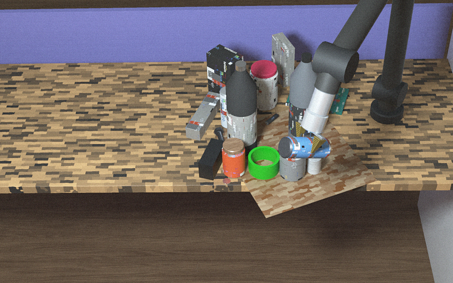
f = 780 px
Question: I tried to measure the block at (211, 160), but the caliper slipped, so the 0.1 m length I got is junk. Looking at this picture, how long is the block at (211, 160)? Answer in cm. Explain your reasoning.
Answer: Depth: about 225.5 cm
Endpoints: (202, 178), (221, 140)
Apparent size = sqrt((221 - 202)^2 + (178 - 140)^2) = 42 px
Actual size = depth * apparent size / focal length = 225.5 * 42 / 780 = 12.1 cm
